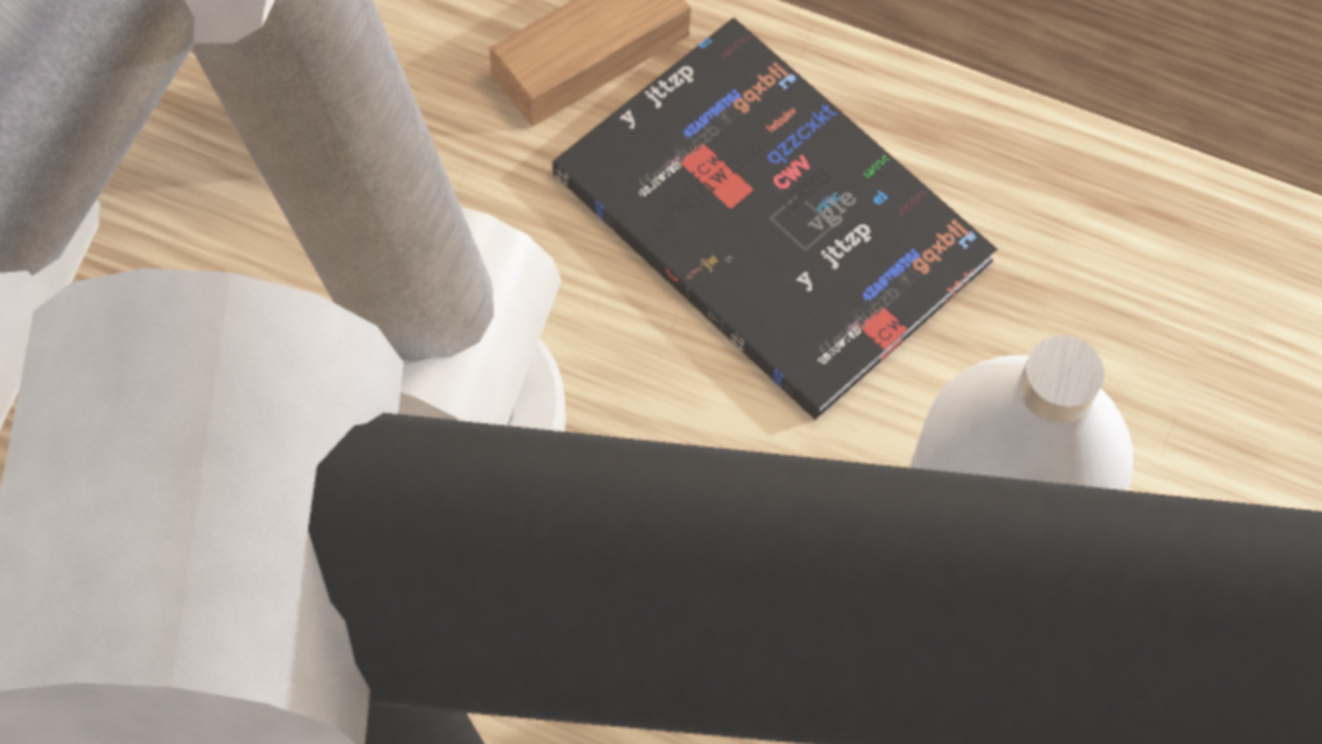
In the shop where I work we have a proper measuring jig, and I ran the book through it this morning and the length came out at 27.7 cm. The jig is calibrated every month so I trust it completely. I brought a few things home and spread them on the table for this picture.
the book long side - 27.7 cm
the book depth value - 155.9 cm
